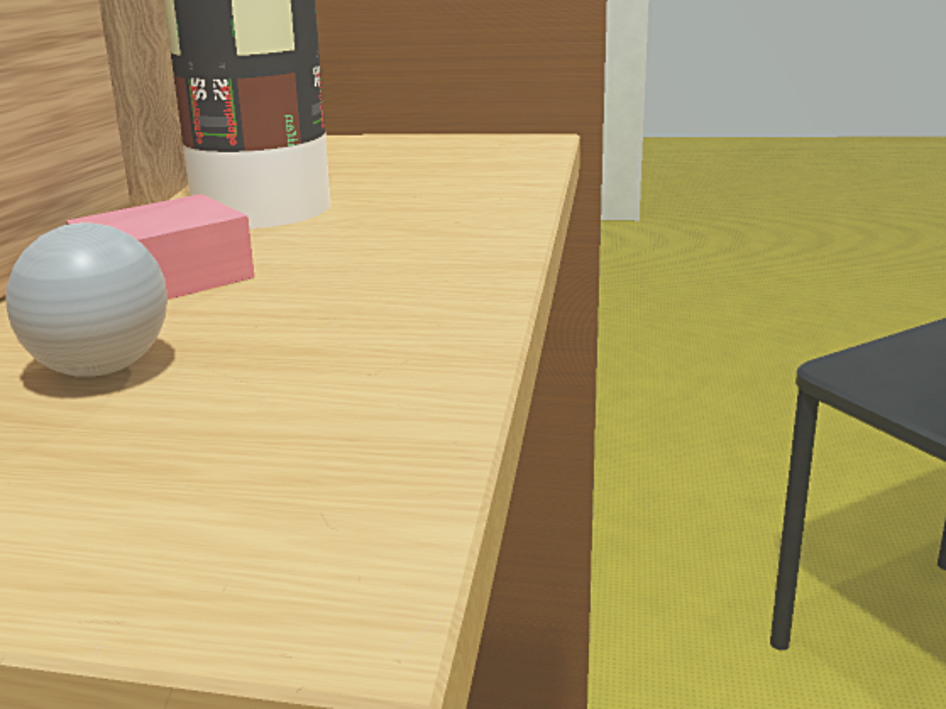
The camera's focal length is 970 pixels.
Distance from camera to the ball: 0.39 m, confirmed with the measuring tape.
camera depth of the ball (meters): 0.39
